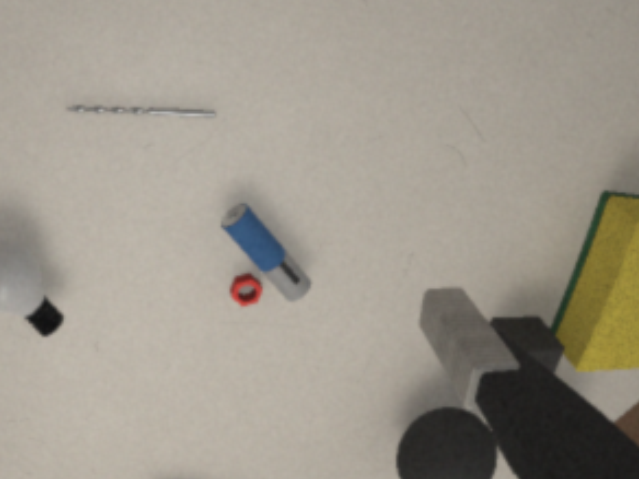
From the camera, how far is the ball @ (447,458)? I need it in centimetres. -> ~33.6 cm.
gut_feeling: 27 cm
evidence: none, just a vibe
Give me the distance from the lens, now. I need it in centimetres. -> ~33.6 cm.
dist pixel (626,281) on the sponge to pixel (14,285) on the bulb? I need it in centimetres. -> ~28.8 cm.
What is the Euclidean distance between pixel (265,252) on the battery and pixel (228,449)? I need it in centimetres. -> ~13.2 cm.
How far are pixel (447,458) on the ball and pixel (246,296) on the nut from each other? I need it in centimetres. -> ~13.5 cm.
